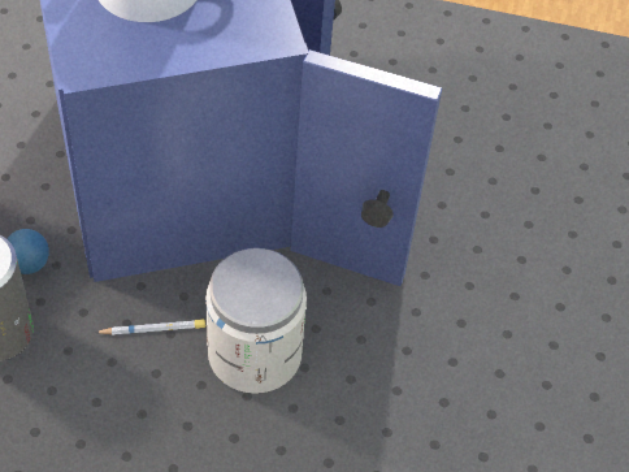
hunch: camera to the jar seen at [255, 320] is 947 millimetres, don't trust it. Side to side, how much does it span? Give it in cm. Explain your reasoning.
Distance from the camera ≈ 111.0 cm
Edges: (207, 320), (303, 320)
Span in the image = 303 − 207 = 96 px
Focal length ≈ 1320 px
Real span = distance from the camera × span in the image ÷ focal length = 111.0 × 96 ÷ 1320 = 8.1 cm
